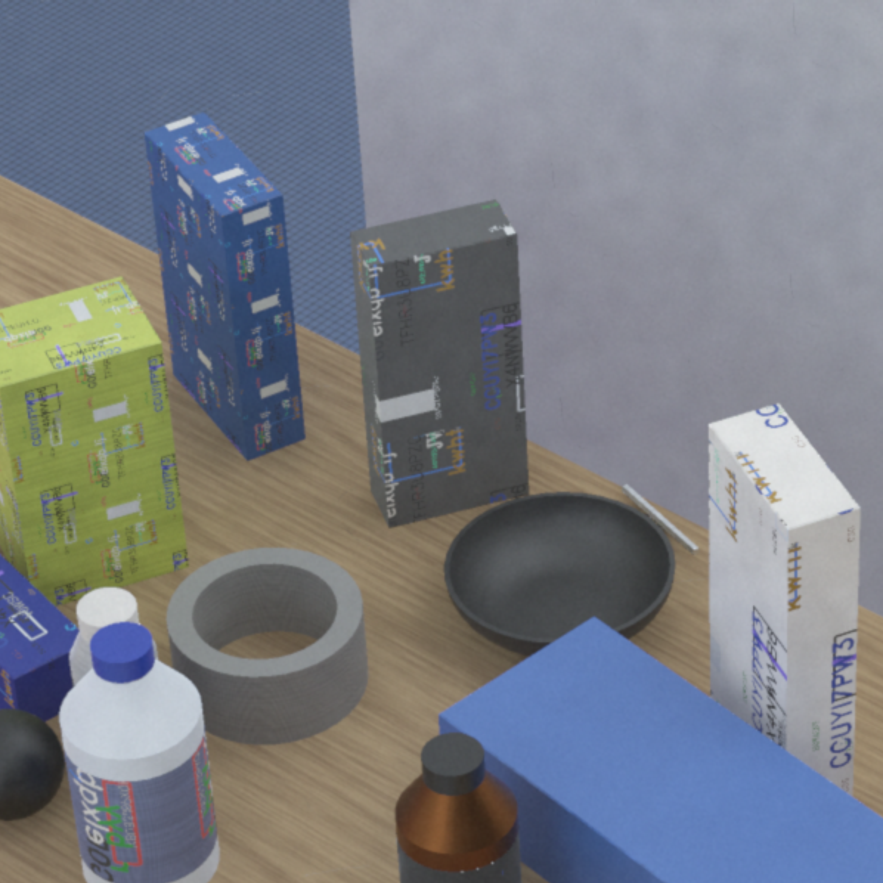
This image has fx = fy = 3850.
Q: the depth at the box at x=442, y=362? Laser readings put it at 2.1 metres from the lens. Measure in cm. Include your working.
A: Distance ≈ 210.0 cm, as given
Answer: 210.0 cm
